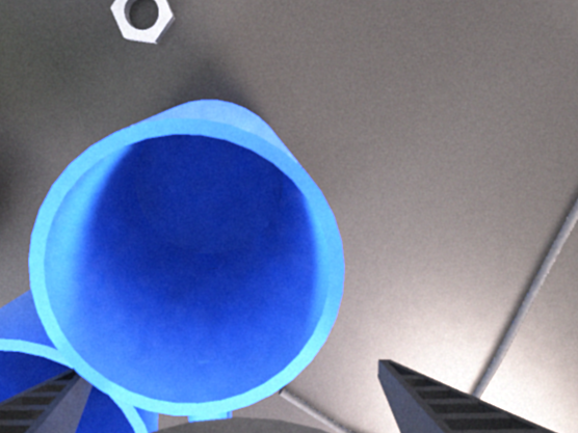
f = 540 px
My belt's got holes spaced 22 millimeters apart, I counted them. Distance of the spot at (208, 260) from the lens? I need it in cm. 21.3 cm
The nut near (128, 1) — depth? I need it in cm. 19.2 cm
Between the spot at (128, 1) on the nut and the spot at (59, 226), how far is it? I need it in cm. 11.3 cm
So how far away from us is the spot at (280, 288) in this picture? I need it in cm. 15.6 cm
